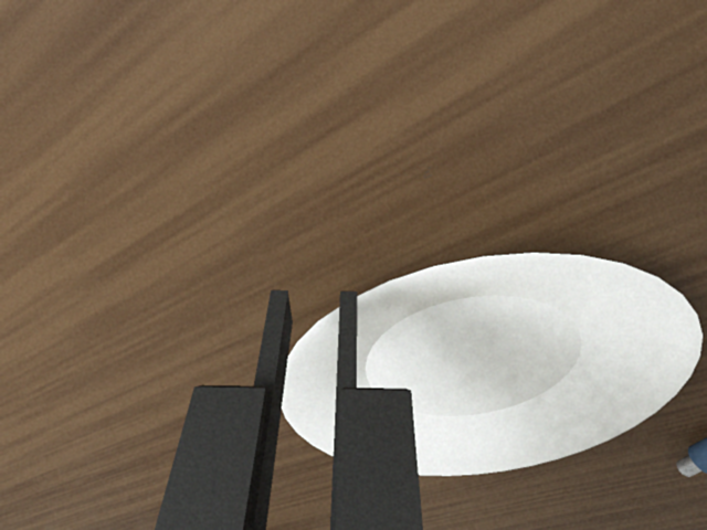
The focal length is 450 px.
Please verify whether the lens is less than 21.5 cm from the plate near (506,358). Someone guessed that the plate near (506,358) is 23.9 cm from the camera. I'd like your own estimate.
Yep
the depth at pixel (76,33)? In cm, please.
It's 10 cm away.
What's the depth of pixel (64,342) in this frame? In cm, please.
Roughly 18 cm.
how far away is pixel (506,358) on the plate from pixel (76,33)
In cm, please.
17.5 cm or so.
